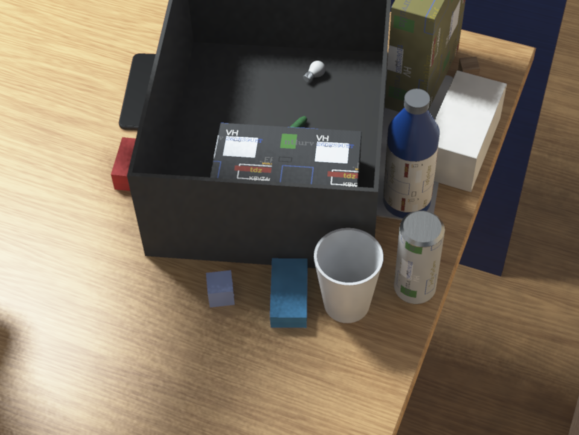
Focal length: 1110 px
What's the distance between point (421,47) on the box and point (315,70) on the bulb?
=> About 0.2 metres.
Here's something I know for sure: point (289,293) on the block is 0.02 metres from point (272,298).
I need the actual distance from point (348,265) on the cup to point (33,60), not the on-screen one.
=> About 0.57 metres.
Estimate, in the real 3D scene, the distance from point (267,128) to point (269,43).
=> About 0.2 metres.
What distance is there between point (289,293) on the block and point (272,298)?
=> 0.02 metres.
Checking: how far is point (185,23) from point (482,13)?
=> About 0.56 metres.
